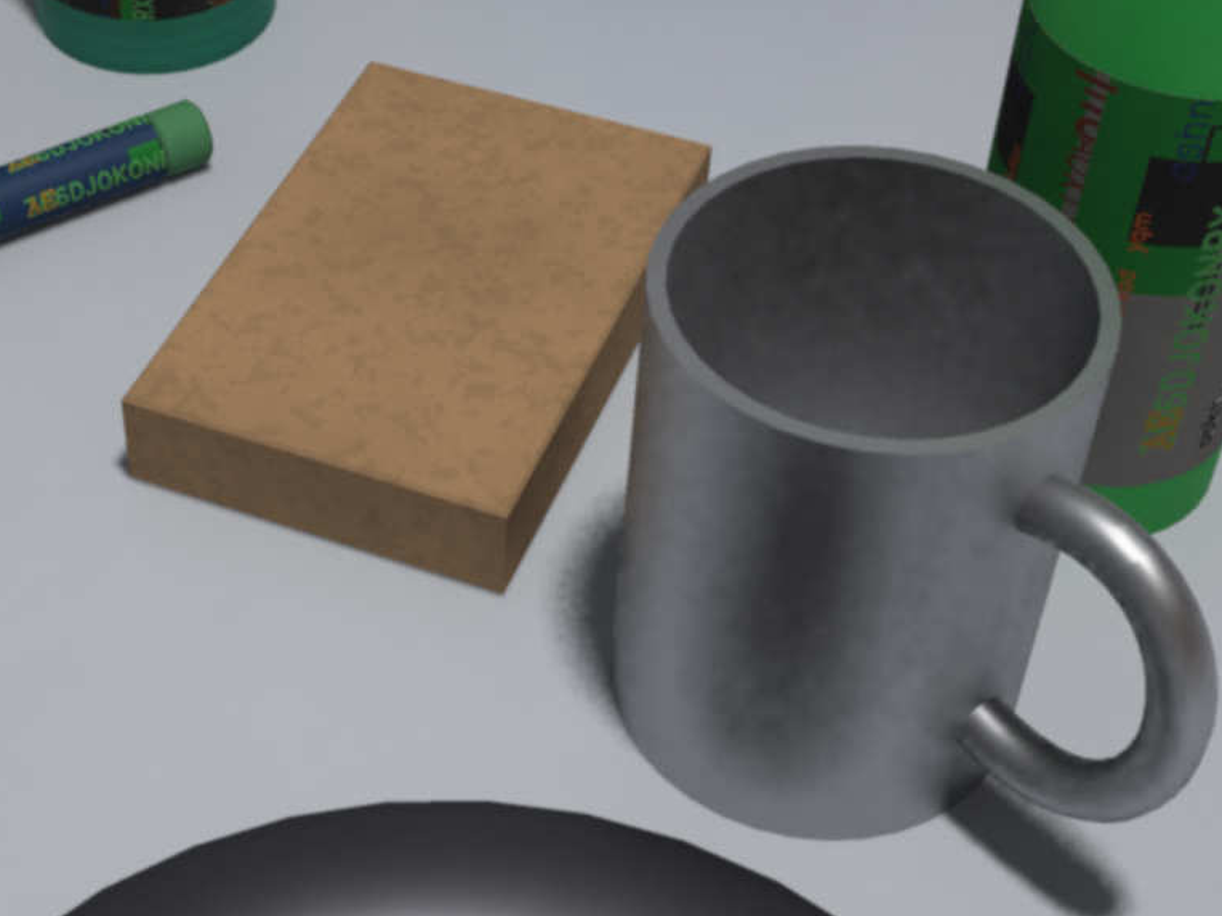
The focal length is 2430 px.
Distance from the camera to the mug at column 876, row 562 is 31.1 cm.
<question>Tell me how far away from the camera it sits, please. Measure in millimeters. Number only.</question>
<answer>311</answer>
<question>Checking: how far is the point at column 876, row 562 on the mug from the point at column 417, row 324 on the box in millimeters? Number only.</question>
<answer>116</answer>
